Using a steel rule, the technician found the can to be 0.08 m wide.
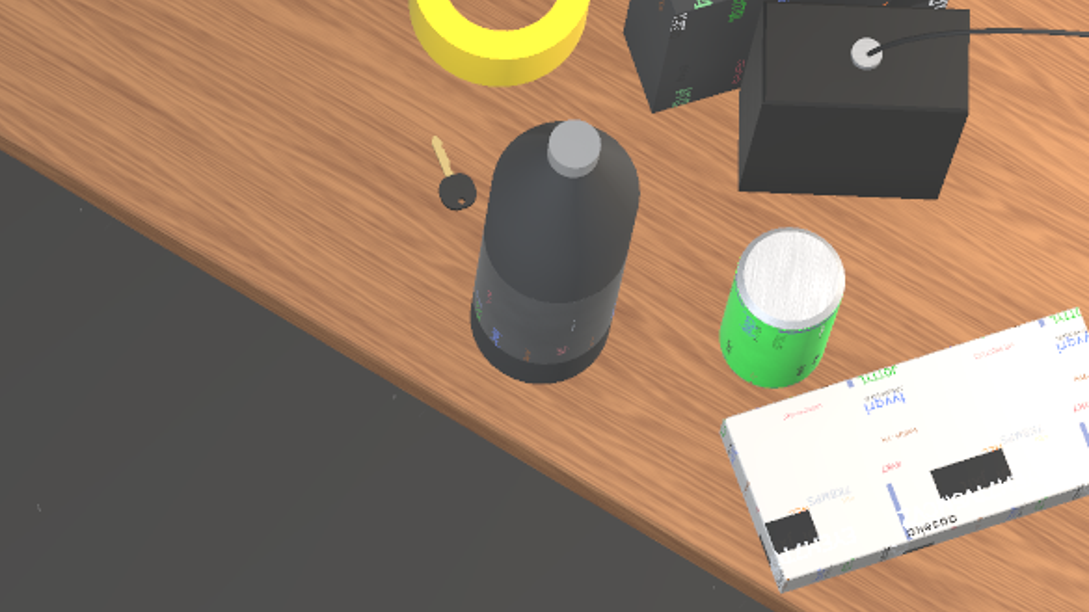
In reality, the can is 0.08 m wide.
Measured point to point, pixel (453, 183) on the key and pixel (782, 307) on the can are 0.32 m apart.
